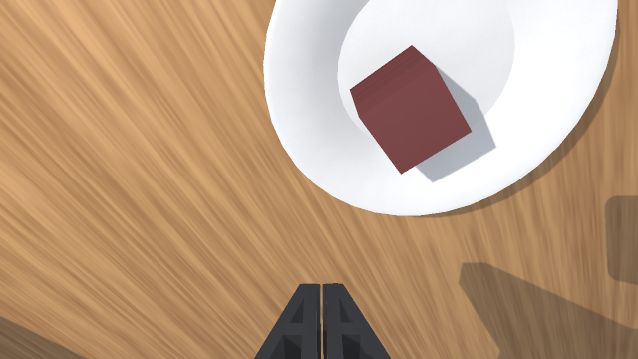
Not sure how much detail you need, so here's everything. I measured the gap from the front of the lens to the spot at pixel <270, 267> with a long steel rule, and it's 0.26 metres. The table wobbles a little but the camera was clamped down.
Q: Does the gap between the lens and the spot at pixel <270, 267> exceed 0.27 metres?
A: no
